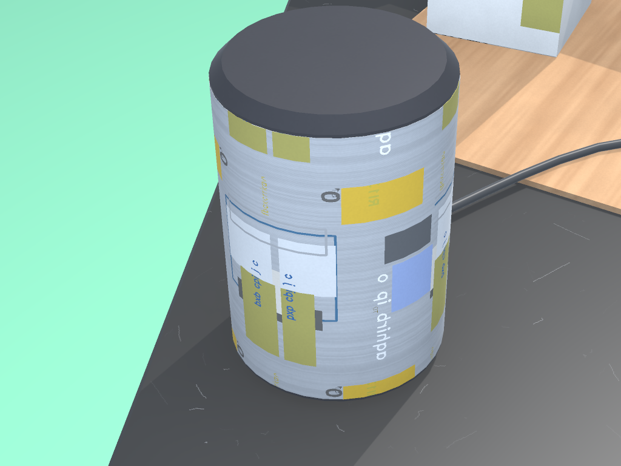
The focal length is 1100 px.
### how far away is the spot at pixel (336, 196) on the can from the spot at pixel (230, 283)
about 2.6 inches

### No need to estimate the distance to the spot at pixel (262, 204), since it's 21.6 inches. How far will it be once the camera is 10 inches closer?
11.6 inches

